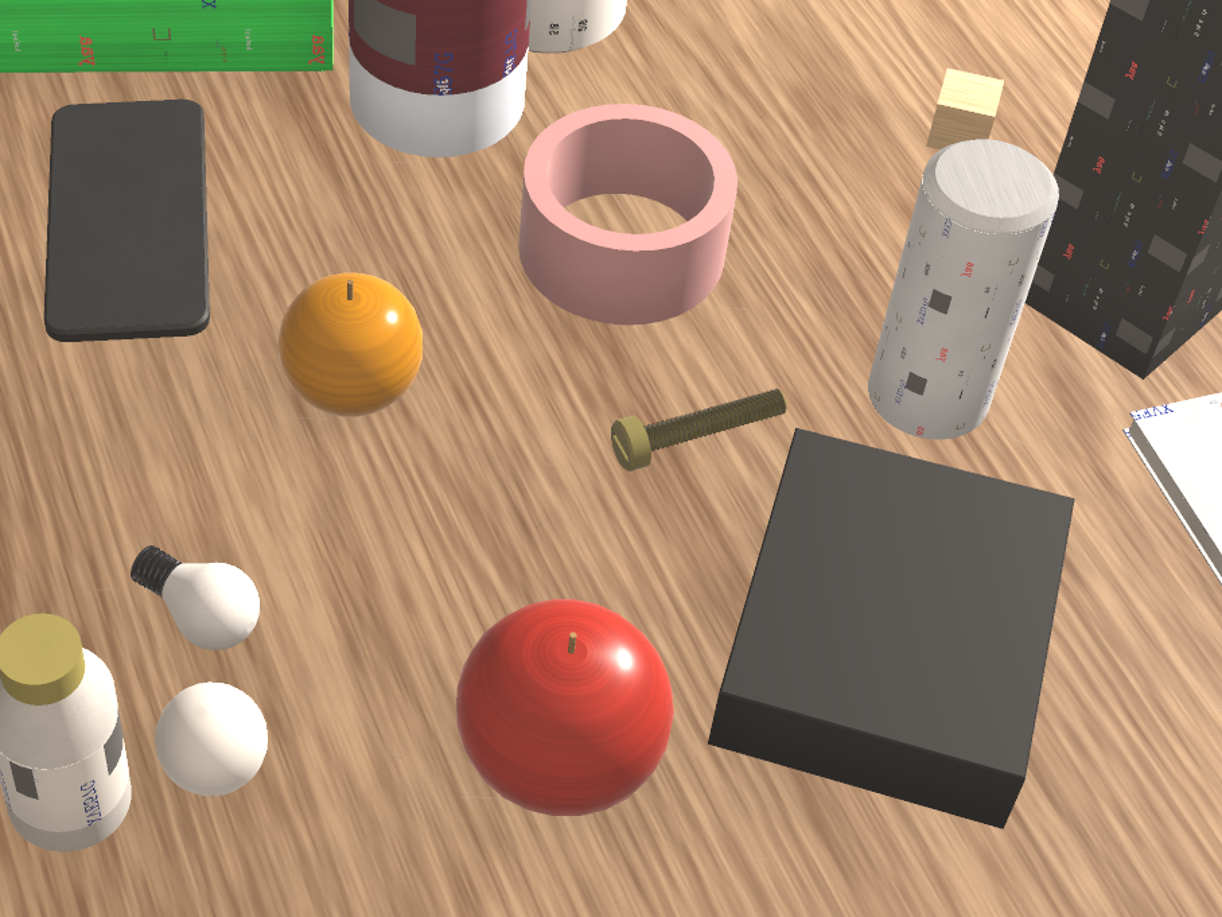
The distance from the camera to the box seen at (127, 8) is 107.3cm.
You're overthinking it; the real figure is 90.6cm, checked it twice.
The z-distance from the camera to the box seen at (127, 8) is 90.6cm.
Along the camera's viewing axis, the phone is 86.4cm out.
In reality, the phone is 6.3cm wide.
